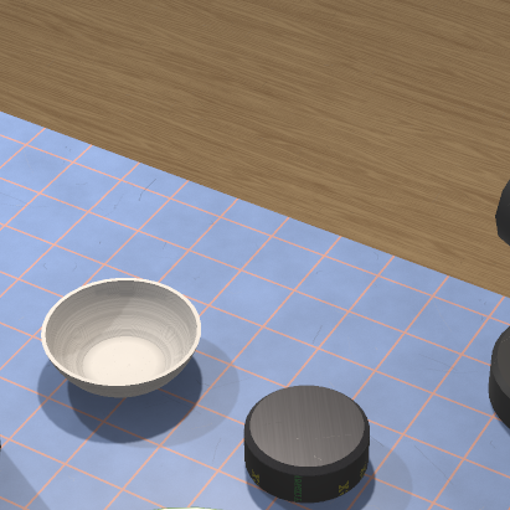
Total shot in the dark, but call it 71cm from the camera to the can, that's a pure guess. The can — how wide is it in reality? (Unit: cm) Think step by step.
Depth ≈ 125.6 cm
Edge pixels: (245, 443), (369, 443)
Apparent size = 369 − 245 = 124 px
Focal length ≈ 1880 px
True size = depth × apparent size ÷ focal length = 125.6 × 124 ÷ 1880 = 8.3 cm
